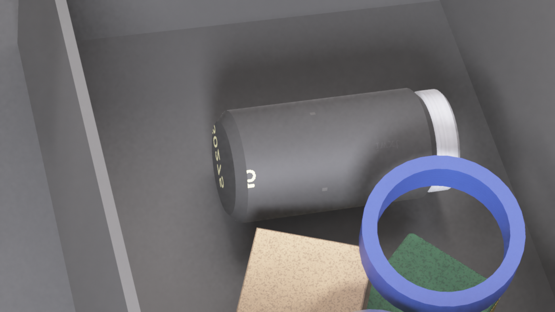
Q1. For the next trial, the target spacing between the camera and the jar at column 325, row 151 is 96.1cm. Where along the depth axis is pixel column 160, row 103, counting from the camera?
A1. 116.5cm.

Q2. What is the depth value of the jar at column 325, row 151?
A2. 107.9cm.

